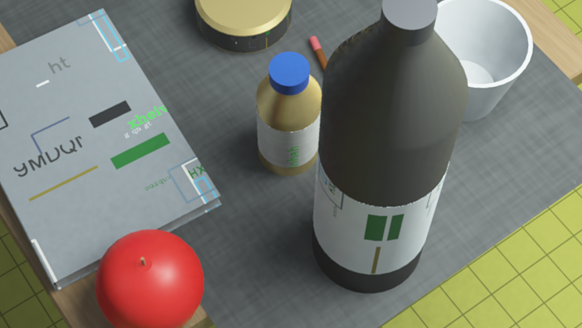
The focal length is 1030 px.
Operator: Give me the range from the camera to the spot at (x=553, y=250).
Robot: 1589 millimetres
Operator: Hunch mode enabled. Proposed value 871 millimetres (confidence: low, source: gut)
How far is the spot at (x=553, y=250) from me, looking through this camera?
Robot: 1589 millimetres
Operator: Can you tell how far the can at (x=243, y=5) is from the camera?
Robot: 887 millimetres
